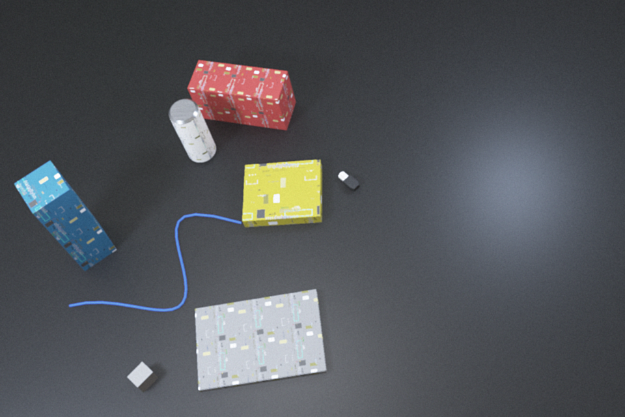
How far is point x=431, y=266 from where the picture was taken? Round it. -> 1.4 m.
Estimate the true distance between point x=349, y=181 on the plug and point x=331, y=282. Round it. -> 0.2 m.
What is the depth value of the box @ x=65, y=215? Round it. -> 1.4 m.
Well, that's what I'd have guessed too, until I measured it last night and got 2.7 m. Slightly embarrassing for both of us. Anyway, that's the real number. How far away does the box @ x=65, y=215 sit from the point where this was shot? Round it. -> 2.7 m.
